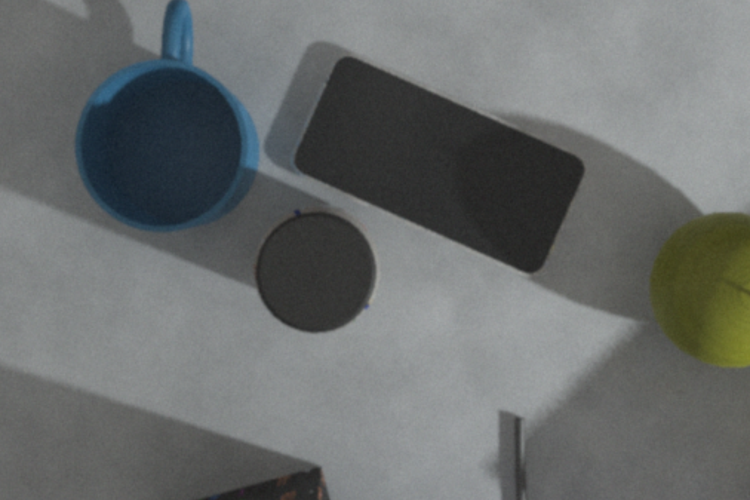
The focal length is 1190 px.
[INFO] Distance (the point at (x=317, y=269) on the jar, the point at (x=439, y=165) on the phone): 14.7 cm
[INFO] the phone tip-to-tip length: 15.5 cm
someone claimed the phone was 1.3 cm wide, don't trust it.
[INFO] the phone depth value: 66.5 cm
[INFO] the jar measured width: 5.7 cm
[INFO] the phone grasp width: 7.4 cm
